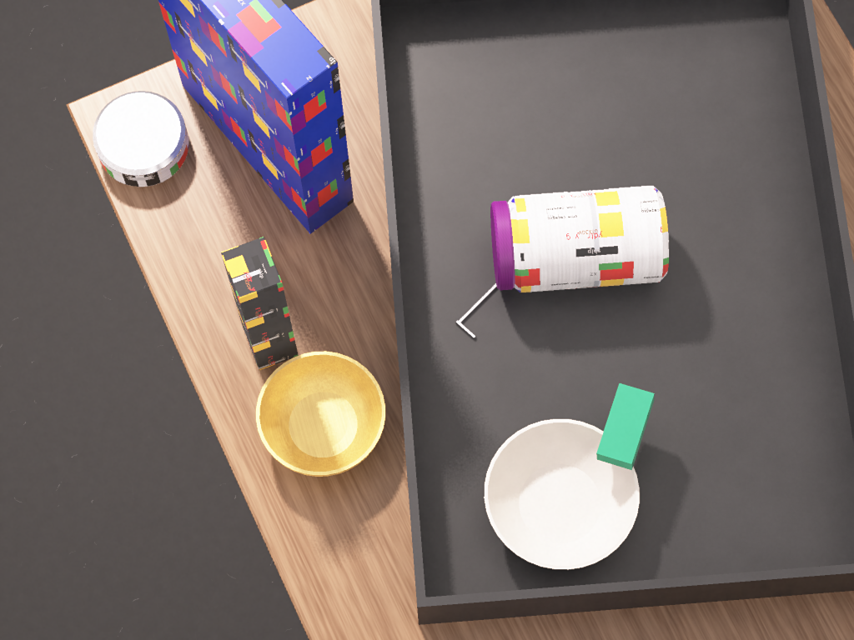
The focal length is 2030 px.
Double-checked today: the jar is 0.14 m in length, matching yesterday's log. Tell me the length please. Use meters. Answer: 0.14 m
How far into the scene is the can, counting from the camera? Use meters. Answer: ~1.7 m
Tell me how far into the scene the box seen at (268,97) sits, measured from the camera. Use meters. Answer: ~1.51 m
